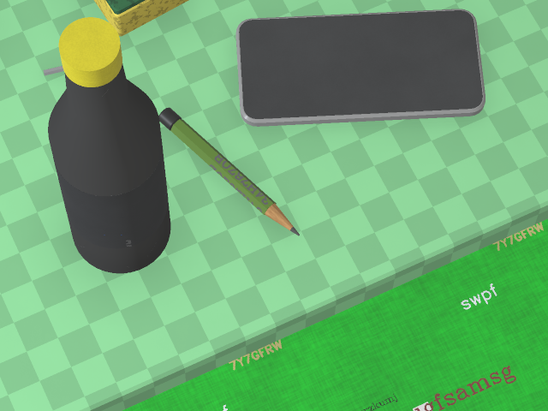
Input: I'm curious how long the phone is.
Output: 6 inches
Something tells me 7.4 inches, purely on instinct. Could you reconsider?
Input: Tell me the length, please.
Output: 6 inches
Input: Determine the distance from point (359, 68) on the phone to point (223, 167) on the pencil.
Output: 4.3 inches
